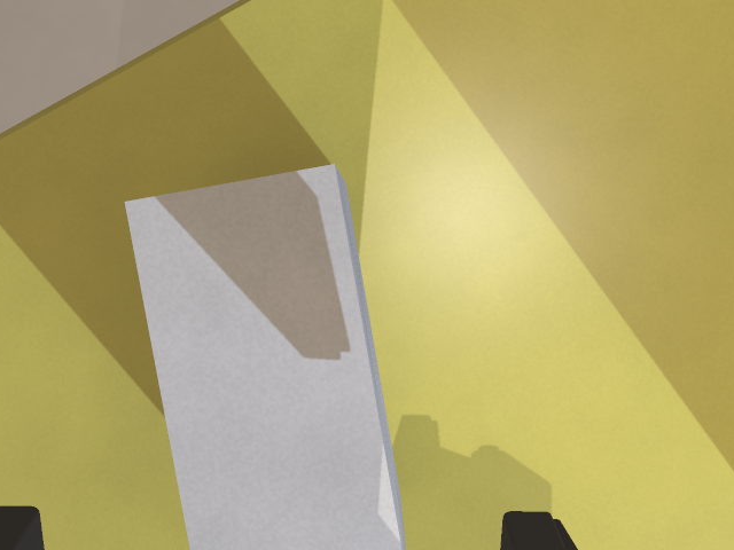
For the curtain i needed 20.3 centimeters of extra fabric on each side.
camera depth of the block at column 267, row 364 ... 13.5 centimeters
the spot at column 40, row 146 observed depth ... 18.7 centimeters
